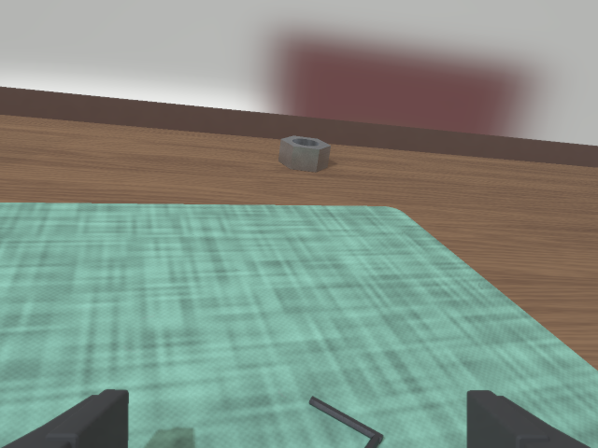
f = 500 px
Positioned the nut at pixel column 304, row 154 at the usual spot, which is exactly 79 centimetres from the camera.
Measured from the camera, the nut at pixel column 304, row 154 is 79 centimetres away.
